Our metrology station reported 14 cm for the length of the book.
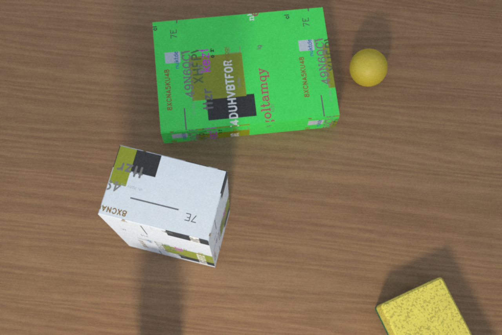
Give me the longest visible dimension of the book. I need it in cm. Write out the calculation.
Actual size = 14.0 cm (from the question)
There's nothing to calculate: the length is 14.0 cm.
